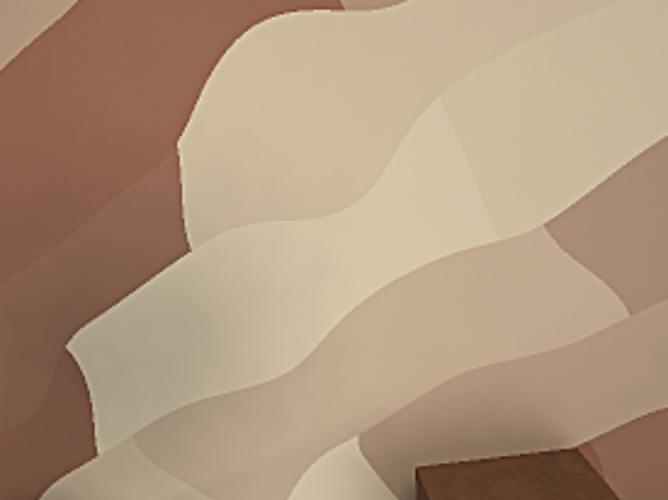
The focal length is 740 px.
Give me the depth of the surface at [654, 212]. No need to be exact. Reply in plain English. The depth is 13 centimetres.
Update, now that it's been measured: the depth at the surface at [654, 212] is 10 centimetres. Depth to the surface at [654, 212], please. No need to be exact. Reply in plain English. 10 centimetres, as you mentioned.
